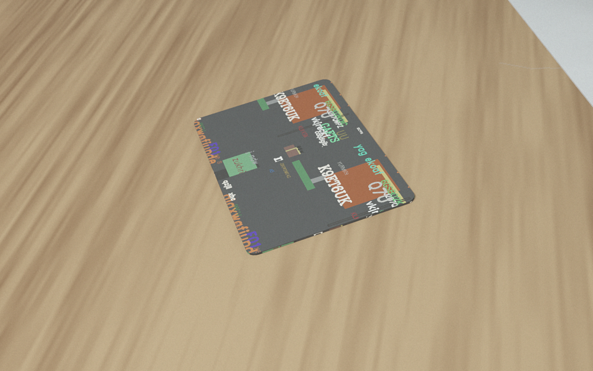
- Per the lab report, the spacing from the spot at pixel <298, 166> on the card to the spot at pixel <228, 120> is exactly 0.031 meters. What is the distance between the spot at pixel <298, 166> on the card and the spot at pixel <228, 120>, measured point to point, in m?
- 0.031 meters
